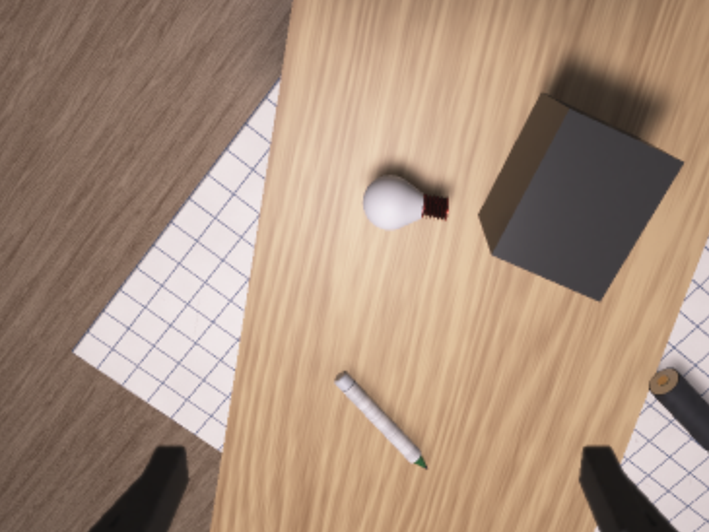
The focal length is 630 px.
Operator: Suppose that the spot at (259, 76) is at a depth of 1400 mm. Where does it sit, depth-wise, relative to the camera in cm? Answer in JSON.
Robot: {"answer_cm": 140}
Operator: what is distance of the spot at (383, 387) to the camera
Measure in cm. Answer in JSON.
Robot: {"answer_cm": 47.7}
